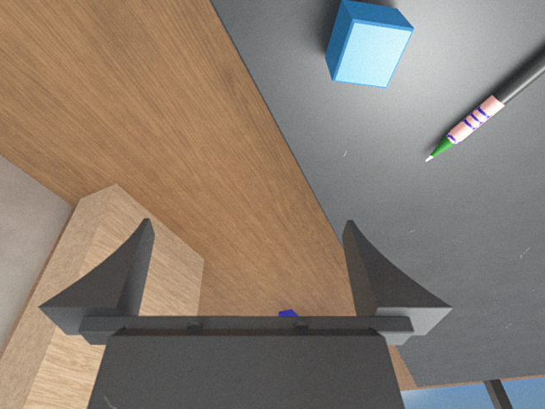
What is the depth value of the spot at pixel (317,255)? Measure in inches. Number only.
61.8
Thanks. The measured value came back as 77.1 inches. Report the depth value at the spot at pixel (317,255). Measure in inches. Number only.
77.1
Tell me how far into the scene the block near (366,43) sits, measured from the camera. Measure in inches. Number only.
9.2
